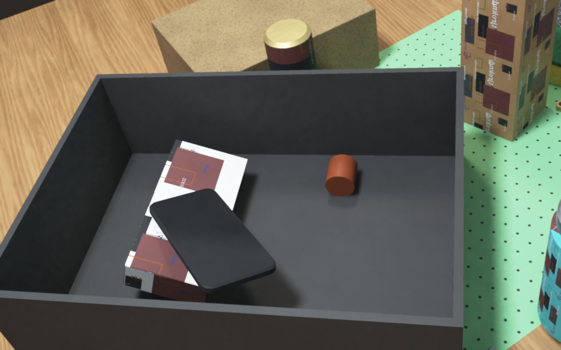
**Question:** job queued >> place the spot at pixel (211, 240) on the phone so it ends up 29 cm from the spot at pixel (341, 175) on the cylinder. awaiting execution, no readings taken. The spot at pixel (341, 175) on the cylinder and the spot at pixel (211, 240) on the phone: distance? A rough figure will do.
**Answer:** 17 cm

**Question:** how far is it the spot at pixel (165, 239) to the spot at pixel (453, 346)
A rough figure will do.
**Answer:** 30 cm

